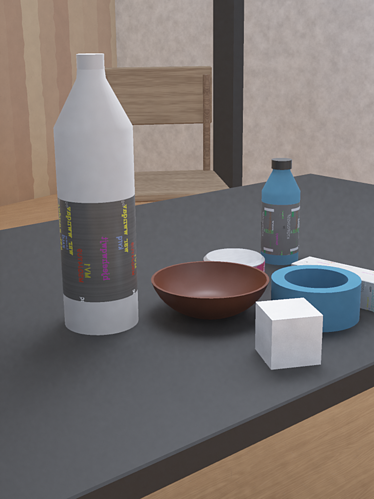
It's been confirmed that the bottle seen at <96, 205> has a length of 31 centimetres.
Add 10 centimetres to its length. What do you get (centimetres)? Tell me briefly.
That would be 41 centimetres.
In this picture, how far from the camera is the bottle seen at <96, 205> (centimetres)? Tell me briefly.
The bottle seen at <96, 205> has a depth from the camera of 80.5 centimetres.
